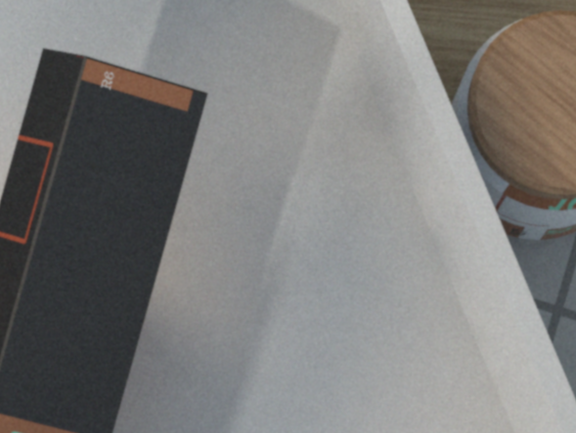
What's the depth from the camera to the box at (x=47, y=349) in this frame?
Approximately 4ft.
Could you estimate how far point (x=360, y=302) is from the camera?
Approximately 4.3ft.
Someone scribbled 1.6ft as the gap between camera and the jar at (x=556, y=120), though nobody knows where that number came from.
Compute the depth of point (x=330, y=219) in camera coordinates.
Approximately 4.4ft.
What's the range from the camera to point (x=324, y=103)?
Approximately 4.4ft.
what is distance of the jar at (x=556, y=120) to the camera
Approximately 4.1ft.
